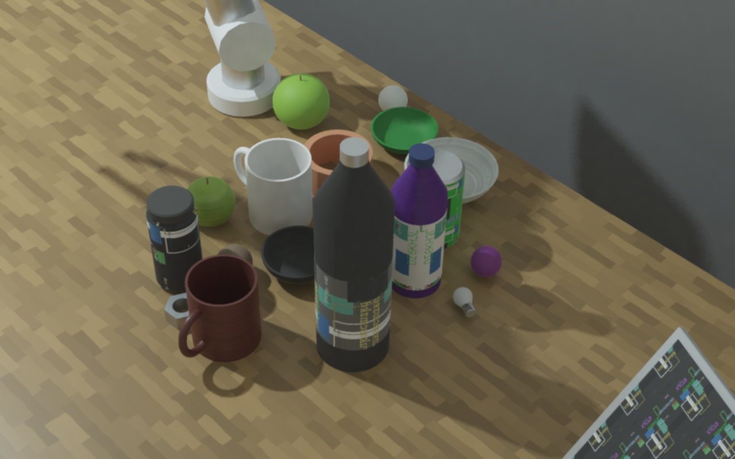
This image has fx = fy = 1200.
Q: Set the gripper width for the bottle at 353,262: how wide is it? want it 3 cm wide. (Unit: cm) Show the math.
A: Distance ≈ 131.4 cm
Endpoints: (314, 254), (392, 254)
Span in the image = 392 - 314 = 78 px
Actual span = distance × span in the image / focal length = 131.4 × 78 / 1200 = 8.5 cm
